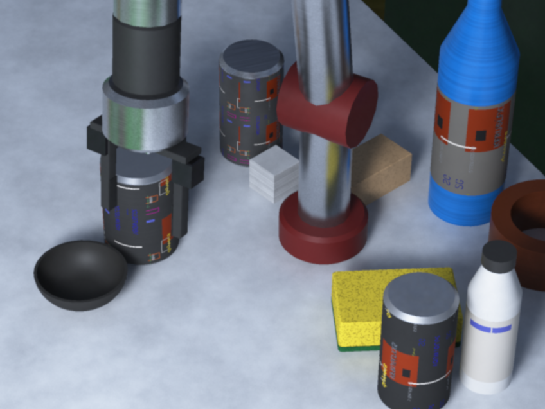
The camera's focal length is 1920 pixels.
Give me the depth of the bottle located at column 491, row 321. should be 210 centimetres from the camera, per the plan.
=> 169 centimetres
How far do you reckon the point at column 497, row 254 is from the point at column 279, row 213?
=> 30 centimetres
